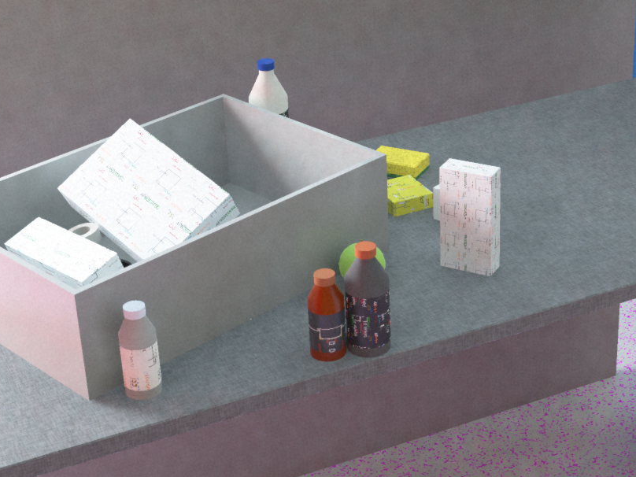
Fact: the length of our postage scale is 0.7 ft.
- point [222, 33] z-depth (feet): 9.1
